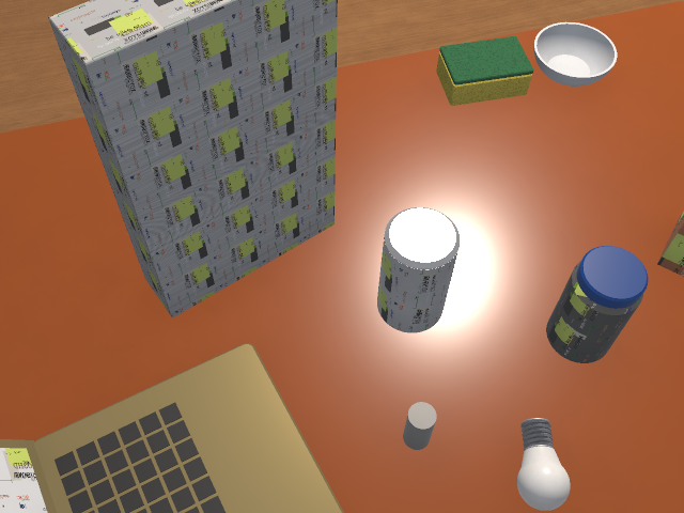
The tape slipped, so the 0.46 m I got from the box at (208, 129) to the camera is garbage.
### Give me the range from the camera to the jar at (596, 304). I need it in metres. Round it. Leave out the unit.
0.64

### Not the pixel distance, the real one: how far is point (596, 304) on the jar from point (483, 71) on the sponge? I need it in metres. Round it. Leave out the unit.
0.36

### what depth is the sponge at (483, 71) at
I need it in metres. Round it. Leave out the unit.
0.89

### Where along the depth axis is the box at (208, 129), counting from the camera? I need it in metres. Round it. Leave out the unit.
0.59

